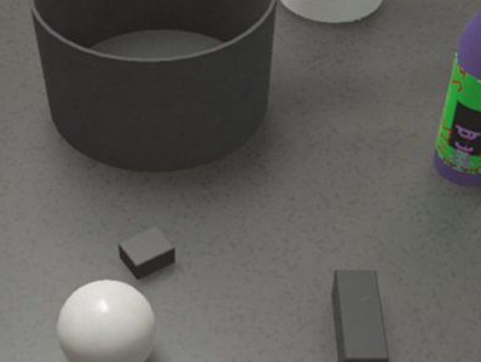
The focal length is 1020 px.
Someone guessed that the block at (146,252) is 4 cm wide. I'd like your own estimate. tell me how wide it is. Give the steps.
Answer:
Depth ≈ 76.2 cm
Endpoints: (123, 263), (170, 242)
Span in the image = sqrt((170 - 123)^2 + (263 - 242)^2) = 51 px
Physical span = depth * span in the image / focal length = 76.2 * 51 / 1020 = 3.8 cm
